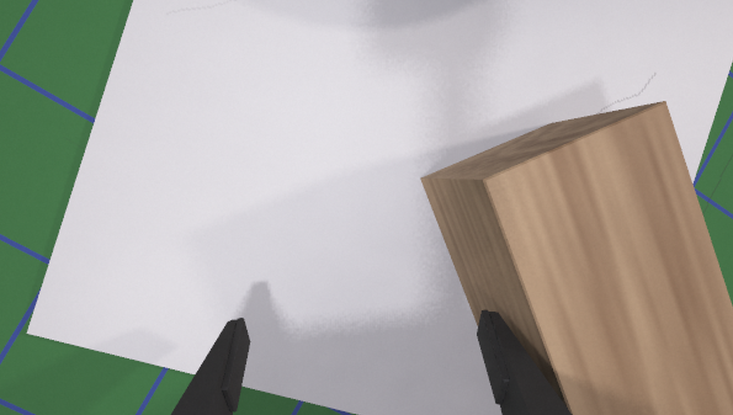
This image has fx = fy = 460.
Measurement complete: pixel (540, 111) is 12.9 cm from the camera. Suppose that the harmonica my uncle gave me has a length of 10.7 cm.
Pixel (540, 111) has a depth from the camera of 12.9 cm.
